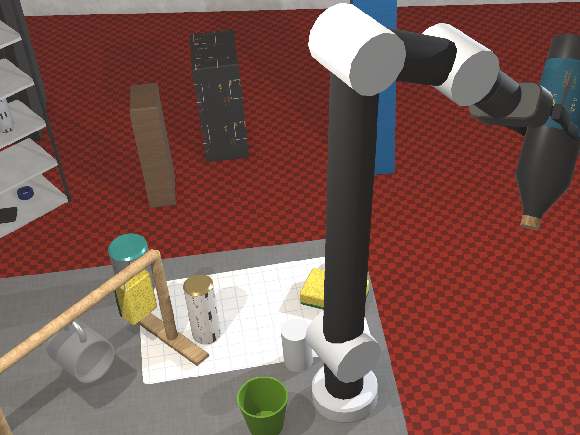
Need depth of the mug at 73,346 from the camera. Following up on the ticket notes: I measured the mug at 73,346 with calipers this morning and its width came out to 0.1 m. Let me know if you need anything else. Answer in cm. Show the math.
Real size ≈ 10.0 cm (given)
Opposite edges: (58, 332), (106, 371)
Size in pixels = √((106 - 58)² + (371 - 332)²) = 62 px
Focal length ≈ 950 px
Distance from the camera = focal length × real size / size in pixels = 950 × 10.0 / 62 = 153.2 cm
